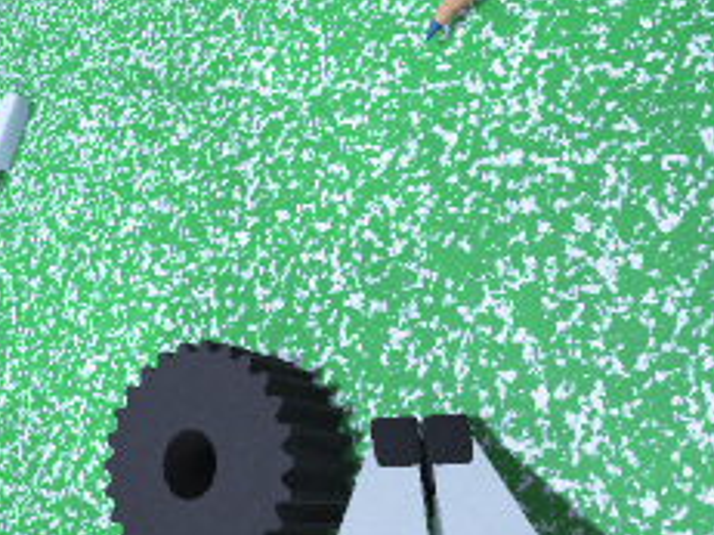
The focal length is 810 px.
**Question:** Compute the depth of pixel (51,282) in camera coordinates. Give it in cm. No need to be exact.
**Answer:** Approximately 21 centimeters

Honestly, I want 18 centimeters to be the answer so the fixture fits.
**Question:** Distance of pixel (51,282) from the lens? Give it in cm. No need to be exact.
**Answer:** Approximately 21 centimeters

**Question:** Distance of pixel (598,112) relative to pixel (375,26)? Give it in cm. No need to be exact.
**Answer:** Approximately 6 centimeters

